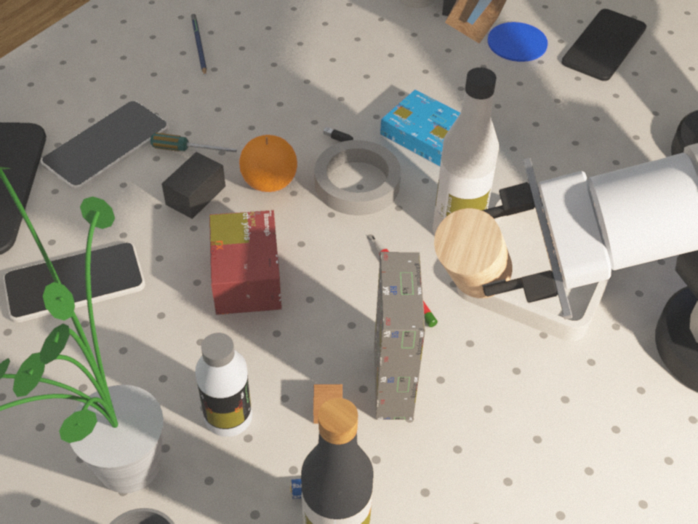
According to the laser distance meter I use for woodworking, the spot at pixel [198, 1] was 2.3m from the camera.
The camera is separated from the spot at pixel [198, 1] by 2.3m.
